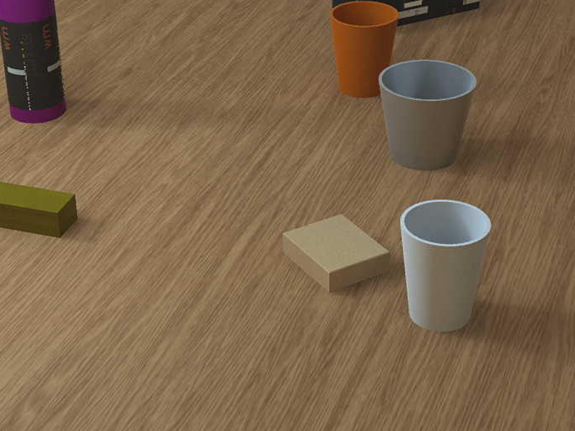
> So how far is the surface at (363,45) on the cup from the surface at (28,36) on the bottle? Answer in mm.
338 mm
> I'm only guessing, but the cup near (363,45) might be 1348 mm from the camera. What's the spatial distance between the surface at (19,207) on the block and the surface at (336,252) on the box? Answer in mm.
283 mm
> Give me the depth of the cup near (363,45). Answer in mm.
1311 mm
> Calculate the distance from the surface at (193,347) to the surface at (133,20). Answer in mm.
667 mm
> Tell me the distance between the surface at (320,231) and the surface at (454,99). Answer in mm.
191 mm
